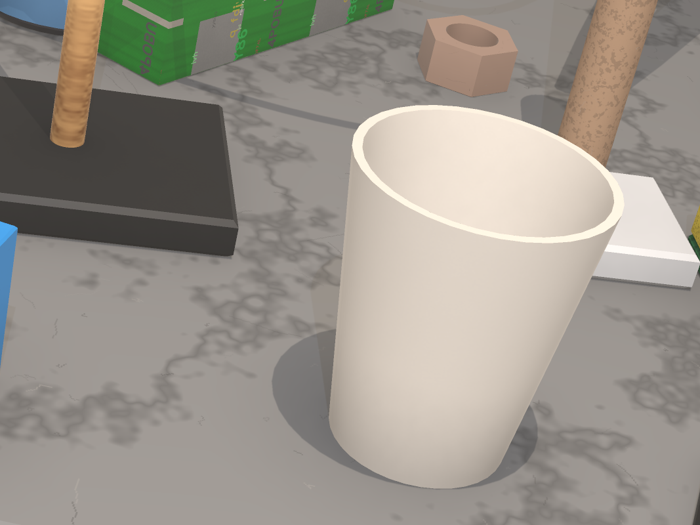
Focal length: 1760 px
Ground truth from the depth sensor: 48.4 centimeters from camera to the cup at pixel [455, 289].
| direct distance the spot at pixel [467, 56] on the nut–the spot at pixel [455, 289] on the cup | 30.9 centimeters |
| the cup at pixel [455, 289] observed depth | 48.4 centimeters |
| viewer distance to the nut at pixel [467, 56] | 77.6 centimeters |
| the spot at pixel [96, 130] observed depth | 65.1 centimeters |
